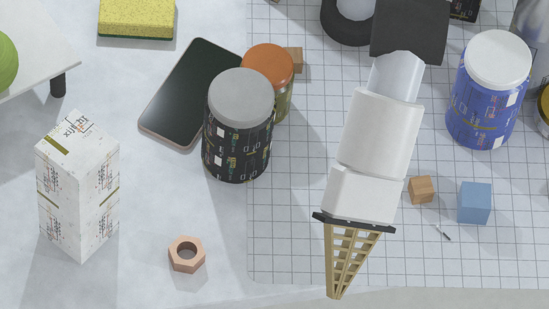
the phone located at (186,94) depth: 2.4 metres
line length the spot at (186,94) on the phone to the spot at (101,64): 0.12 metres
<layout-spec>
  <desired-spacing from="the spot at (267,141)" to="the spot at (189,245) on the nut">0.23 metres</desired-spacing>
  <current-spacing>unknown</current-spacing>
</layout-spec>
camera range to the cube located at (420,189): 2.34 metres
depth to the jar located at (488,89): 2.28 metres
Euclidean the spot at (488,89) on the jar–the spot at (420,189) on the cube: 0.15 metres
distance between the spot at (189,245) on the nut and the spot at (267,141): 0.15 metres
